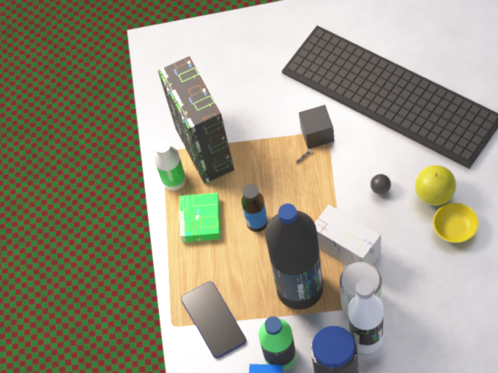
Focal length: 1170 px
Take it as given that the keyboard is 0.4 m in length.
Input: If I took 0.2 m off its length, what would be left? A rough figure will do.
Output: 0.2 m.
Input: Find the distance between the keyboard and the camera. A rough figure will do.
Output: 2.2 m.
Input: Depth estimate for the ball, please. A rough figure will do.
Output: 2.1 m.
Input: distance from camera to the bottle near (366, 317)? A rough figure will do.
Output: 1.8 m.
